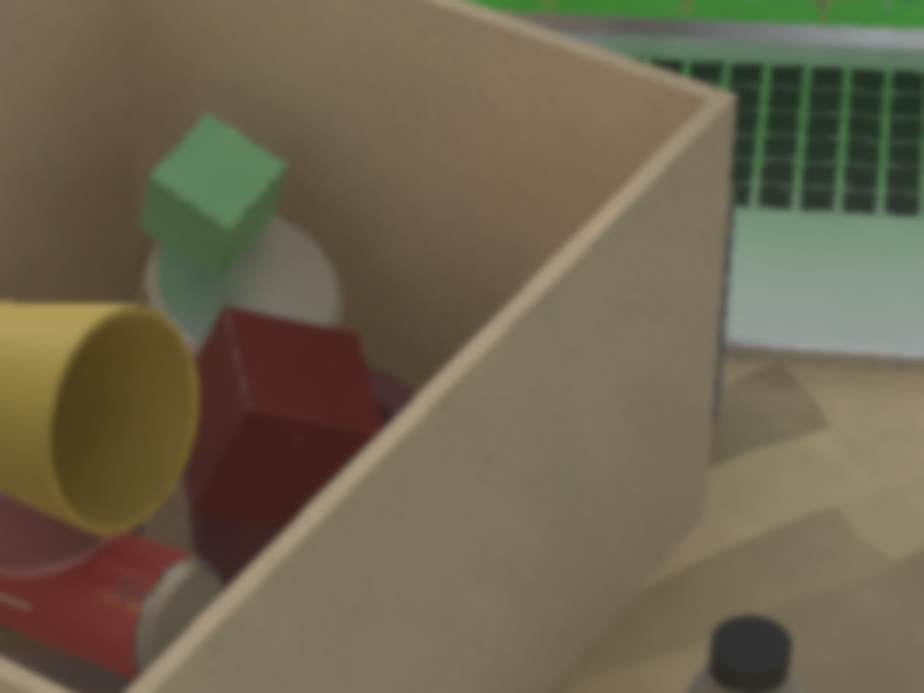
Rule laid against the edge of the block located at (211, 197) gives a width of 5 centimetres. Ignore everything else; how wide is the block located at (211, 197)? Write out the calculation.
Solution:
True size ≈ 5.0 cm (from the question)
So the width is 5.0 cm.
